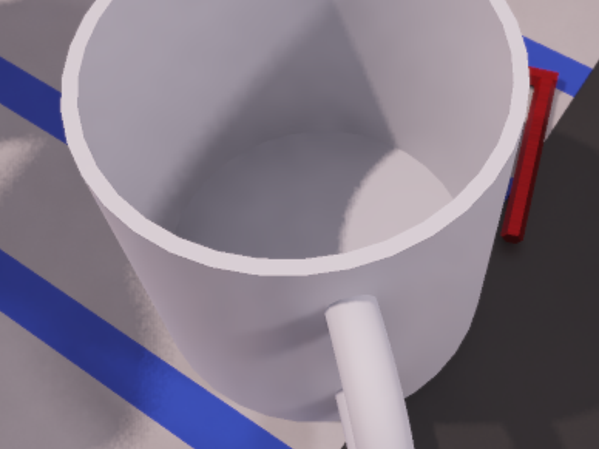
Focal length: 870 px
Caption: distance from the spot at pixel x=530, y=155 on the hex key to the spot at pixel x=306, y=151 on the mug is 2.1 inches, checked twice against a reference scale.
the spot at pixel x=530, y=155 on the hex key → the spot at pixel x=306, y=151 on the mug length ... 2.1 inches
